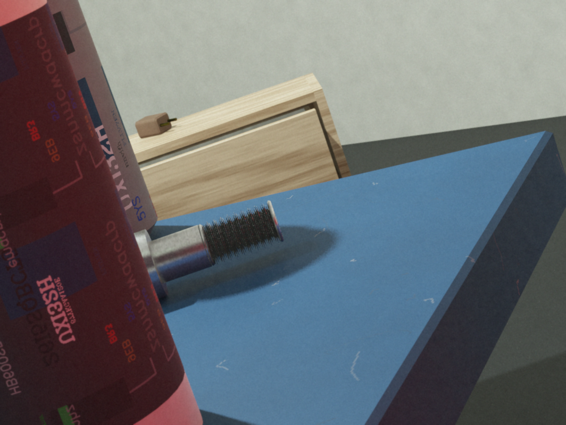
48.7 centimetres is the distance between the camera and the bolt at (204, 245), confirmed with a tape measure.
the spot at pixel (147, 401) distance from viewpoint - 35.8 centimetres.
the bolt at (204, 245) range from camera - 48.7 centimetres.
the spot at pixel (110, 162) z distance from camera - 55.3 centimetres.
